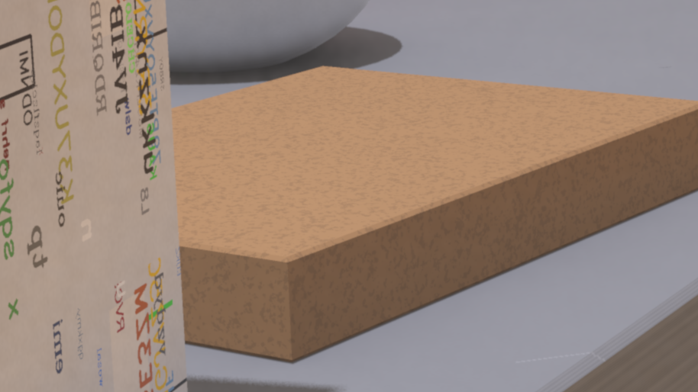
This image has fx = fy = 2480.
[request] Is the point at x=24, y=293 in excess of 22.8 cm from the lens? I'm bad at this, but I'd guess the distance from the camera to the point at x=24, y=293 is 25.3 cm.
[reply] yes
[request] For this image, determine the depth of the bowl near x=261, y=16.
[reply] Around 73.2 cm.
